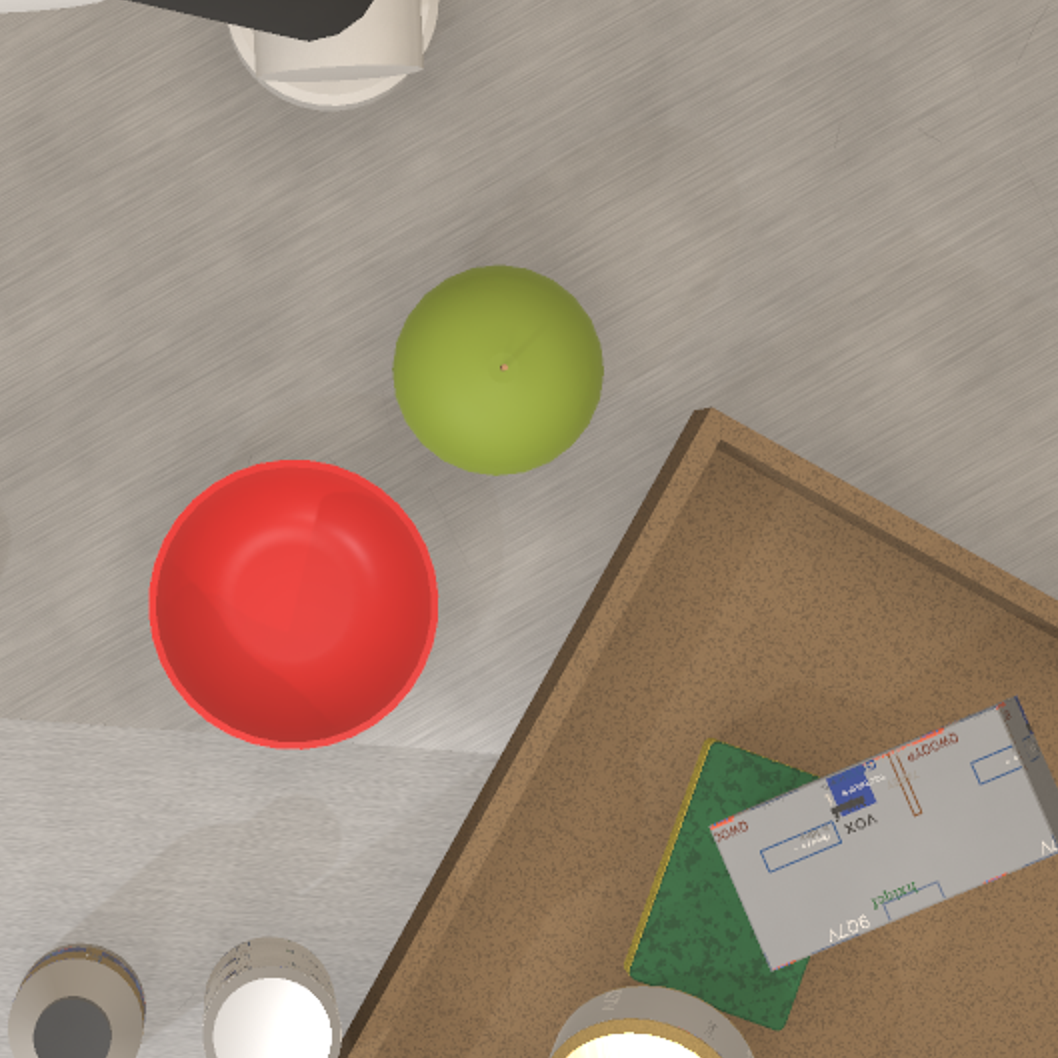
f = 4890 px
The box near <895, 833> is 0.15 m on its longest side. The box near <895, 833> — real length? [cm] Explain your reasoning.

True size ≈ 15.0 cm (as stated)
Answer: 15.0 cm
